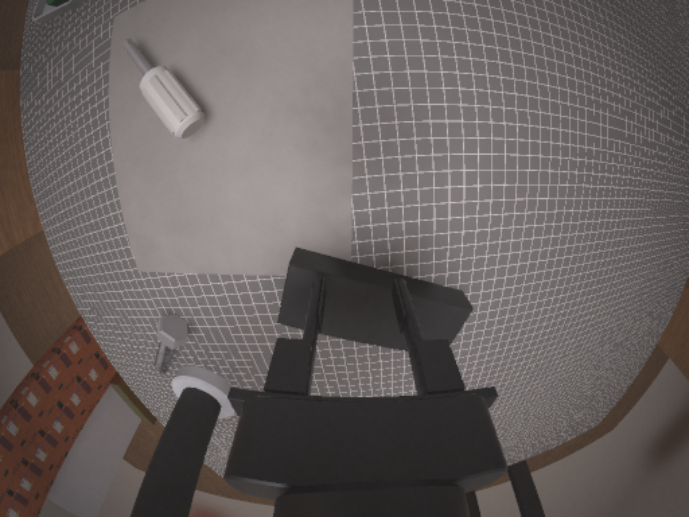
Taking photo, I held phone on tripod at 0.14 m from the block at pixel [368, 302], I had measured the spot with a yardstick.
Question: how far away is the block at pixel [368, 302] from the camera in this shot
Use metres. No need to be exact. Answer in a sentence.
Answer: In camera coordinates, the block at pixel [368, 302] has a depth of 0.14 m.

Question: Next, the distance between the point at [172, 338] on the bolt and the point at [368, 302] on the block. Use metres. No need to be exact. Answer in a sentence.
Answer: Measured point to point, the point at [172, 338] on the bolt and the point at [368, 302] on the block are 0.14 m apart.

